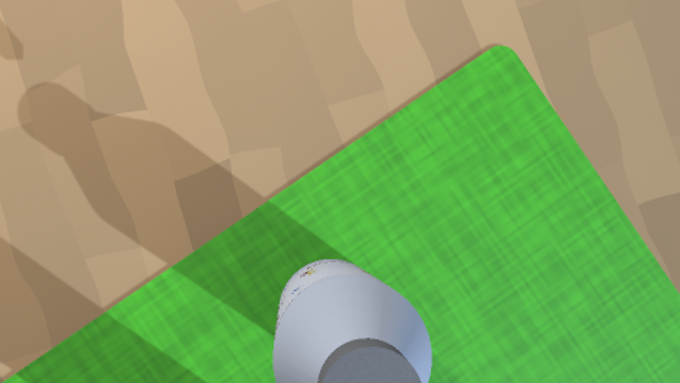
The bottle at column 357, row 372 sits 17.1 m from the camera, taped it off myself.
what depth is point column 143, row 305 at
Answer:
33.4 centimetres
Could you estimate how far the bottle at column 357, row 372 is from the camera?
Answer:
That 17.1 m doesn't fit this picture. I'd estimate 17.1 centimetres.
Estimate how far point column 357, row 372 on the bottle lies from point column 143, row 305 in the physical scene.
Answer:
19.9 centimetres
